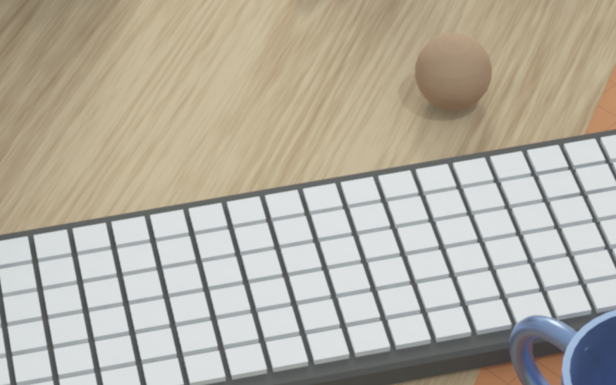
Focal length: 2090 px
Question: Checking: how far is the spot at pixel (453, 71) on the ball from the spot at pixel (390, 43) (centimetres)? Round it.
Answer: 8

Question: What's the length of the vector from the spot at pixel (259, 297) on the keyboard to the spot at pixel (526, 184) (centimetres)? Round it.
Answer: 15

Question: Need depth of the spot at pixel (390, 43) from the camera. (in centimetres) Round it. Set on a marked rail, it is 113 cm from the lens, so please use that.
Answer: 113

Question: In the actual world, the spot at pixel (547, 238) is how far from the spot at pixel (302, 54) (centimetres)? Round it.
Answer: 20

